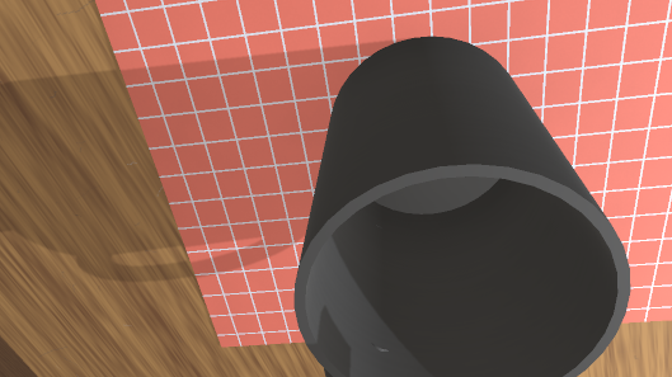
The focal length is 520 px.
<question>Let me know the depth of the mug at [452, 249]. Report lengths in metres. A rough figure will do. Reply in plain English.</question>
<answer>Depth: 0.22 m.</answer>
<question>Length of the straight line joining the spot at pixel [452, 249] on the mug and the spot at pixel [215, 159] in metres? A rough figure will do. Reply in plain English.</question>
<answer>Approximately 0.12 m.</answer>
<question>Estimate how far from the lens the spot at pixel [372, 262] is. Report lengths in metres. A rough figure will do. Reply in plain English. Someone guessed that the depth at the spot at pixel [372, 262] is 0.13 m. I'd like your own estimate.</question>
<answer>Its depth is about 0.21 m.</answer>
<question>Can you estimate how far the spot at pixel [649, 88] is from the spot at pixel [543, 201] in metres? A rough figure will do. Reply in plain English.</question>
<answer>~0.08 m</answer>
